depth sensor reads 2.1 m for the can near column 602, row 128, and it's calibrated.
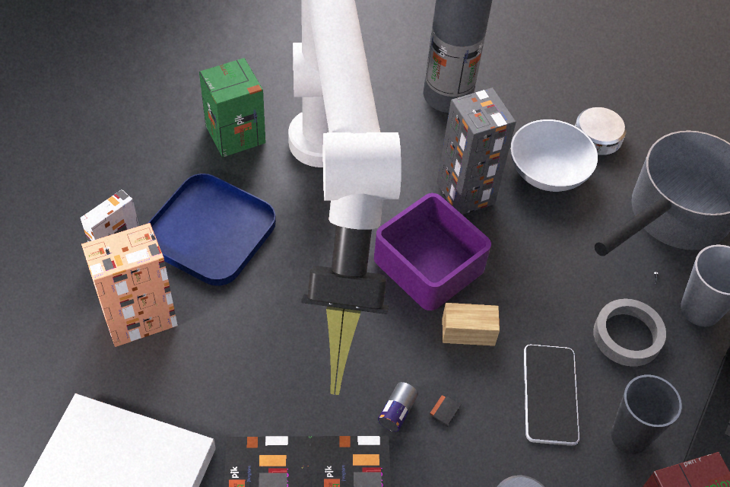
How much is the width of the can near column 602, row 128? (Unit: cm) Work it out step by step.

Distance = 210.0 cm (given)
Opposite edges: (588, 108), (618, 147)
Size in the image = sqrt((618 - 588)^2 + (147 - 108)^2) = 49 px
Focal length: about 1000 px
Real size = distance * size in the image / focal length = 210.0 * 49 / 1000 = 10.3 cm
